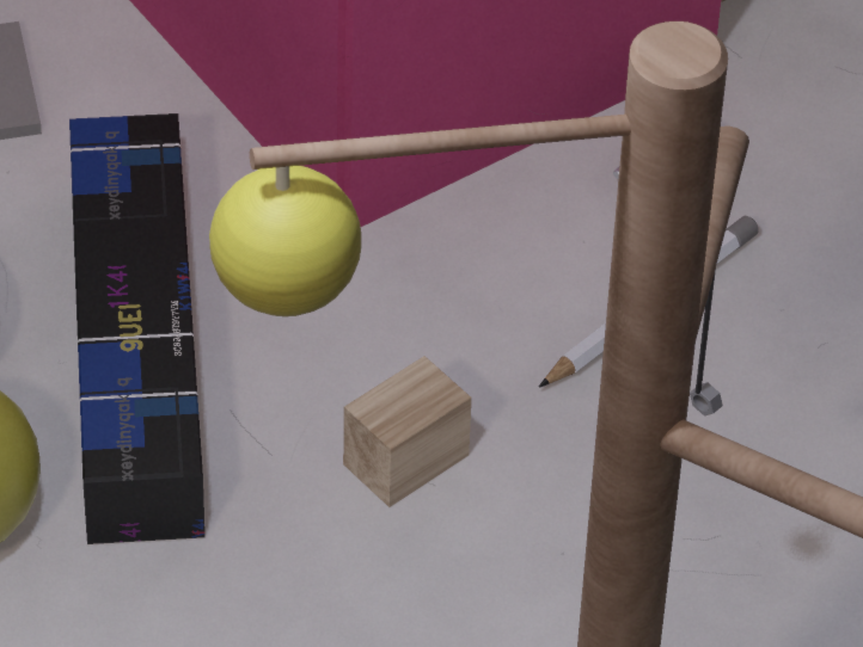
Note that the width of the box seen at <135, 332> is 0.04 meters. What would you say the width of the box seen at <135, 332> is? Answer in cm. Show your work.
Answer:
Actual size: about 4.0 cm (your figure)
So the width is 4.0 cm.
